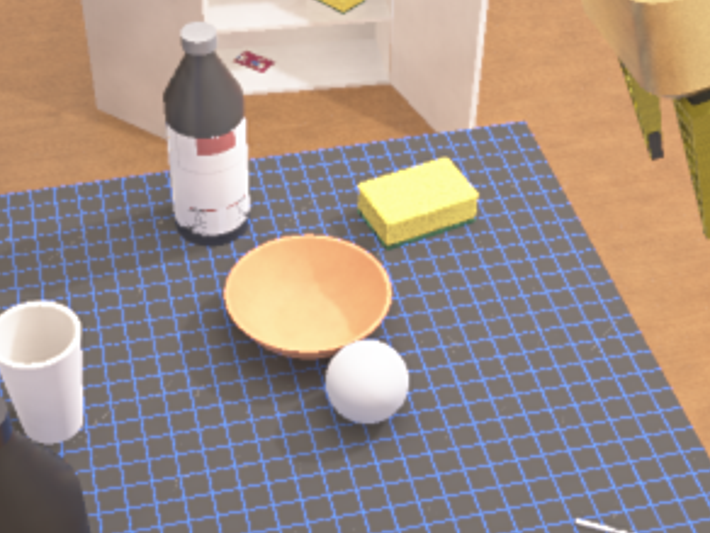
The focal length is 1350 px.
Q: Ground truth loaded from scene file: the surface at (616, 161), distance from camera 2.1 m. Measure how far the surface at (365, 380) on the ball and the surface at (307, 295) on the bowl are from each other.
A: 0.122 m
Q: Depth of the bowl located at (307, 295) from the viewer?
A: 0.879 m
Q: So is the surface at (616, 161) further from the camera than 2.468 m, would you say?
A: no
